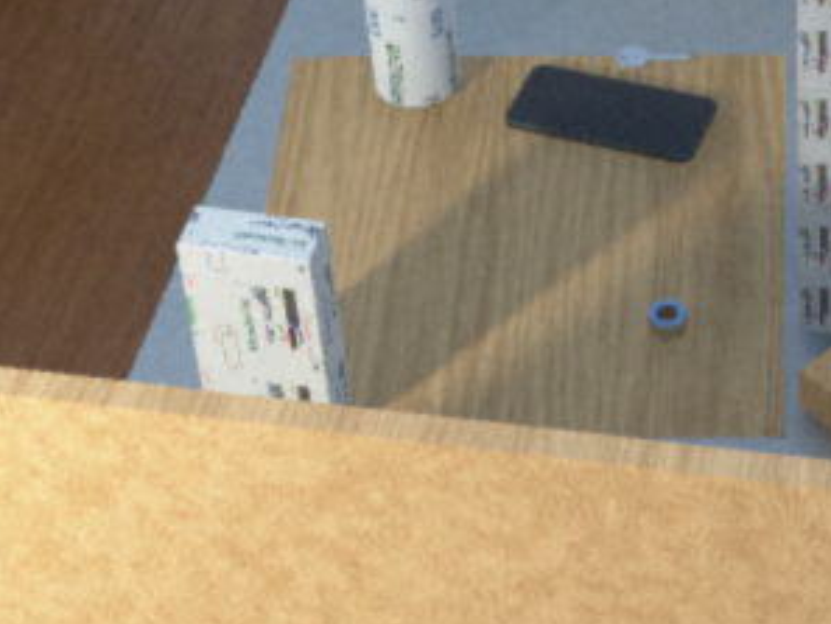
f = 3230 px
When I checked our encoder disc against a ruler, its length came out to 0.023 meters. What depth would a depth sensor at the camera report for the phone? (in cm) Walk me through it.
True size ≈ 15.1 cm
Endpoints: (517, 94), (707, 133)
Size in the image = √((707 − 517)² + (133 − 94)²) = 194 px
Depth = focal length × true size / size in the image = 3230 × 15.1 / 194 = 251.4 cm
